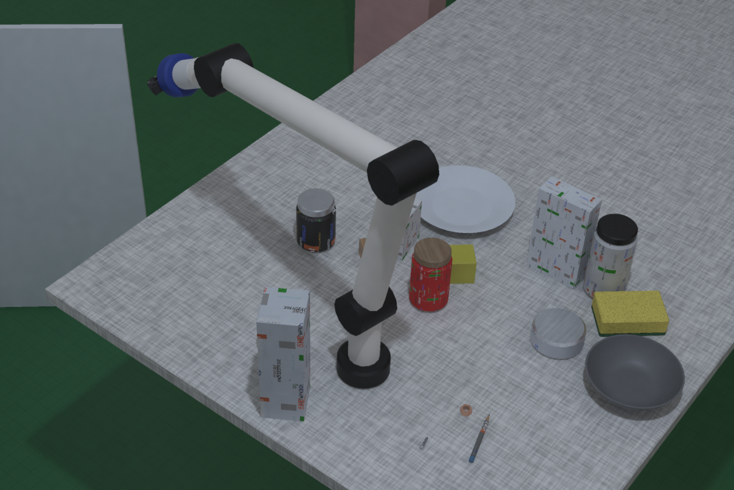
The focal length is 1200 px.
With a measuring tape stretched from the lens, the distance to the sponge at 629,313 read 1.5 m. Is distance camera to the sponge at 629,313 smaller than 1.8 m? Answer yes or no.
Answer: Yes
